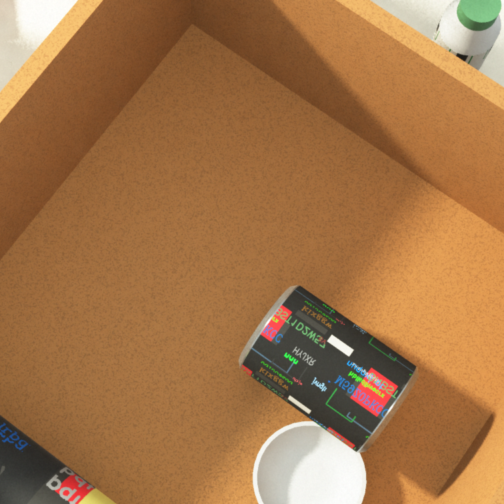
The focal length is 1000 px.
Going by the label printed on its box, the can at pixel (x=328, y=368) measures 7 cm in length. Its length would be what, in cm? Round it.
7 cm
